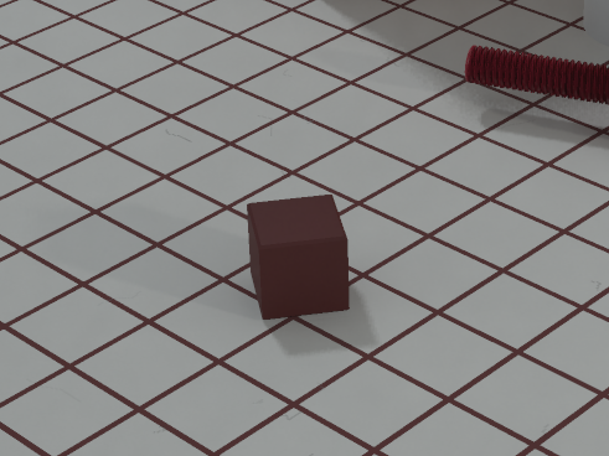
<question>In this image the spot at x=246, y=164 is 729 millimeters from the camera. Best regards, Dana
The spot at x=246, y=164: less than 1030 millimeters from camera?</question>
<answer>yes</answer>
